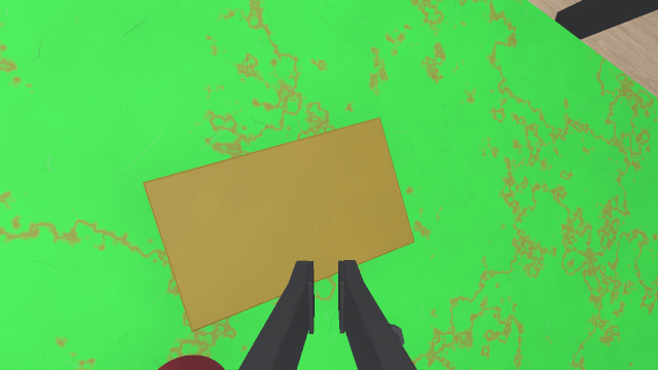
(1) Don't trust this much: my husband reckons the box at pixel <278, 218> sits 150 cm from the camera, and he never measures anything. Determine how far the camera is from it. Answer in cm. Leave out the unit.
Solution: 20.8
